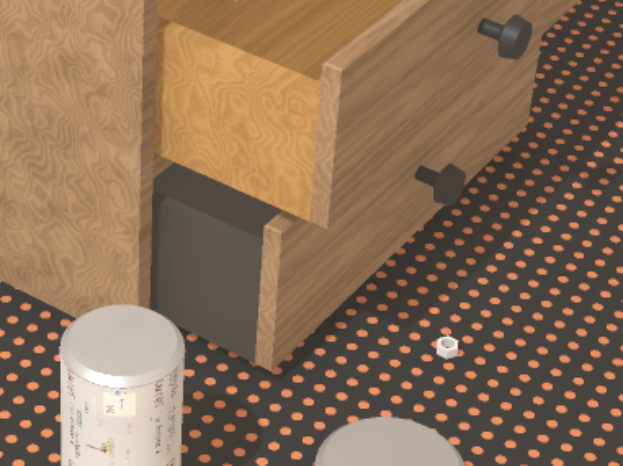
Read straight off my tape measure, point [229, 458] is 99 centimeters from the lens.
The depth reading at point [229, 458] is 99 centimeters.
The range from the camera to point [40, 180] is 102.7 centimeters.
